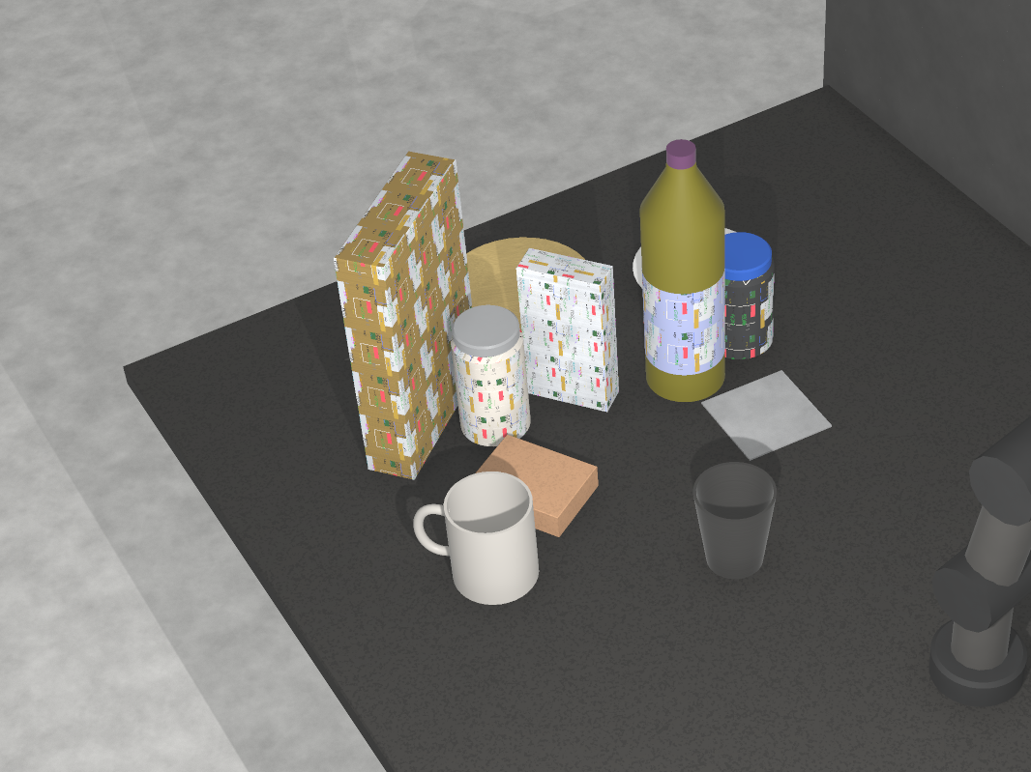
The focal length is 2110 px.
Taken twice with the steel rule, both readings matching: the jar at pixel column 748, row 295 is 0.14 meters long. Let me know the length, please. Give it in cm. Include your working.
Physical size ≈ 14.0 cm (from the question)
So the length is 14.0 cm.
